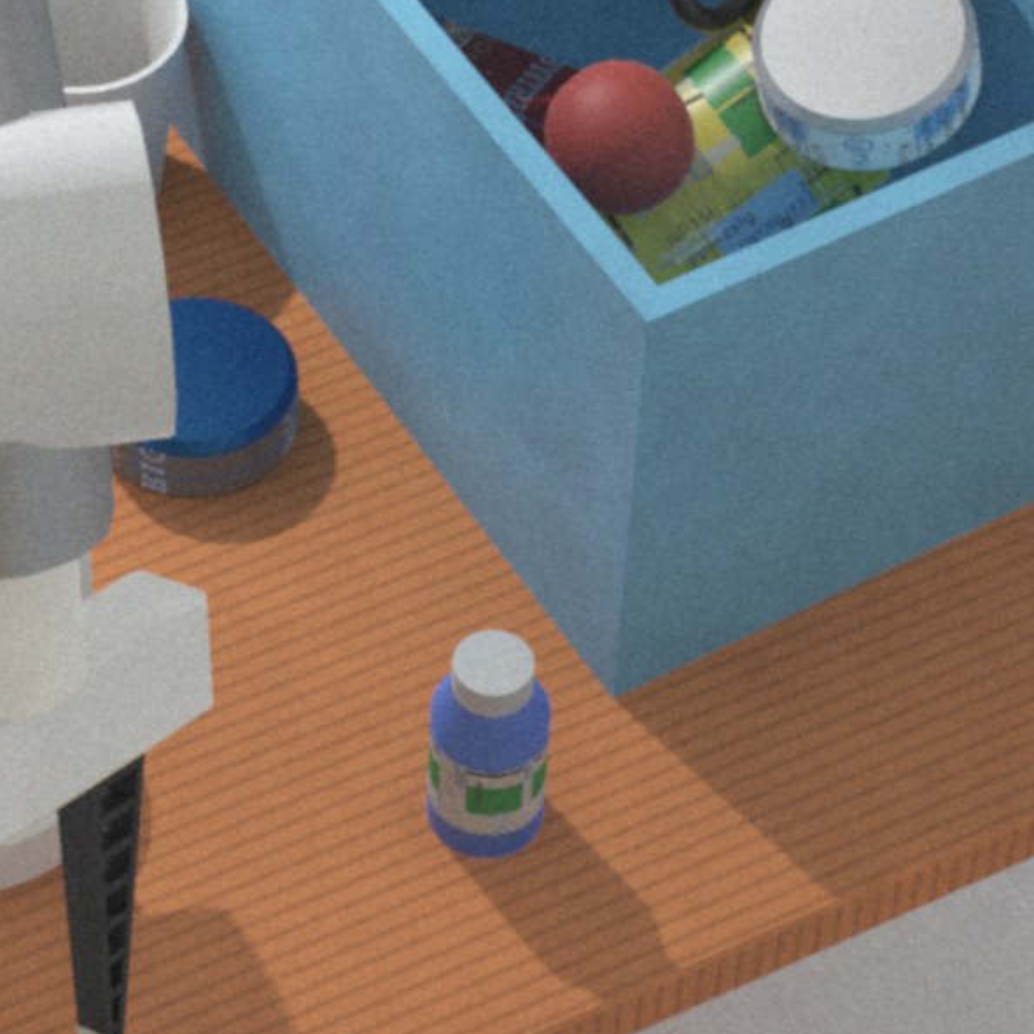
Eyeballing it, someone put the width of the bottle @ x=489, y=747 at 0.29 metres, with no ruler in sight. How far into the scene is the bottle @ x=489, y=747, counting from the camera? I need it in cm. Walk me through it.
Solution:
Physical size ≈ 4.4 cm
Edges: (429, 741), (548, 747)
Size in pixels = sqrt((548 - 429)^2 + (747 - 741)^2) = 119 px
Focal length ≈ 4390 px
Depth = focal length * physical size / size in pixels = 4390 * 4.4 / 119 = 162.3 cm
